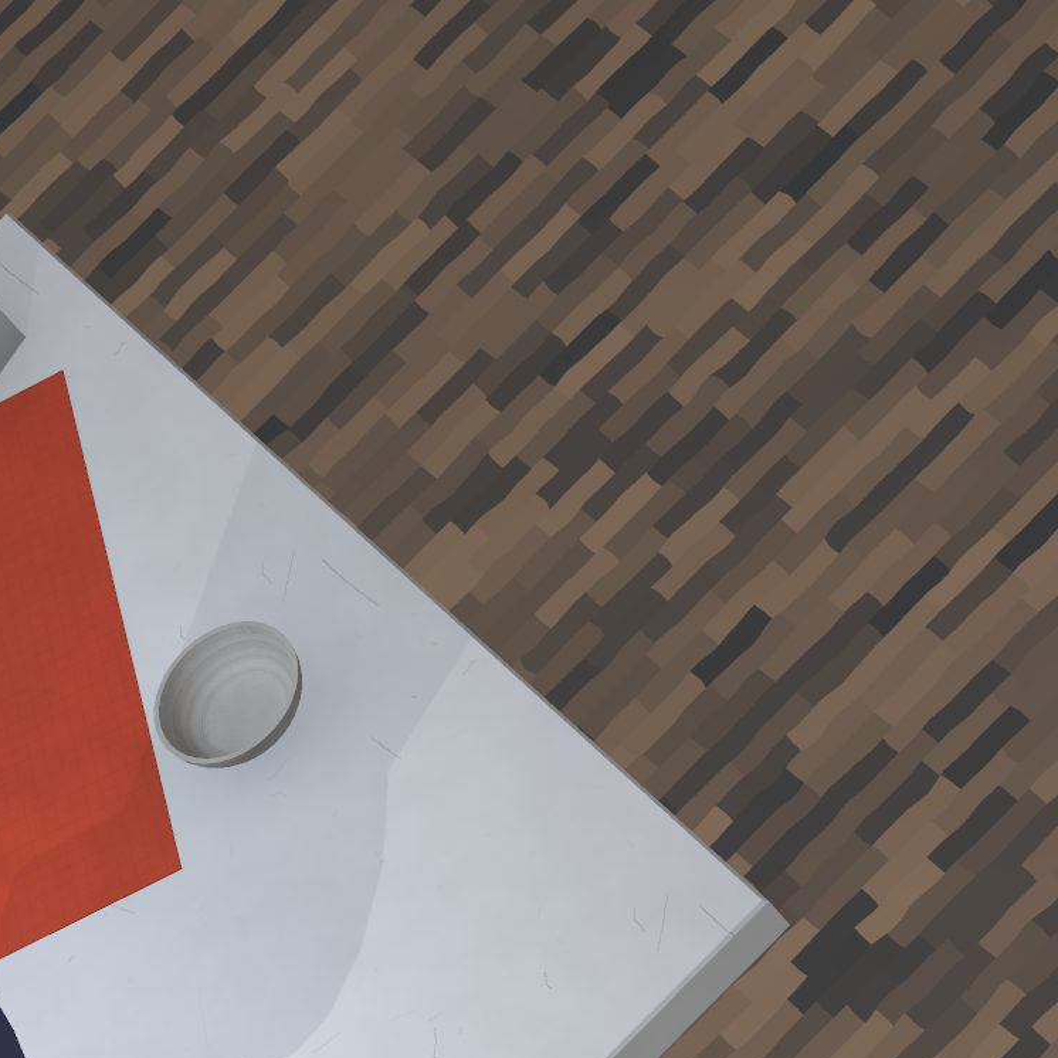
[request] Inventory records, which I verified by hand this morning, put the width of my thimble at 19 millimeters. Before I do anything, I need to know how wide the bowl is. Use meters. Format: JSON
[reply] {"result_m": 0.08}
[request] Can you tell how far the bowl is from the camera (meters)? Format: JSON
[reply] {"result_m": 3.8}
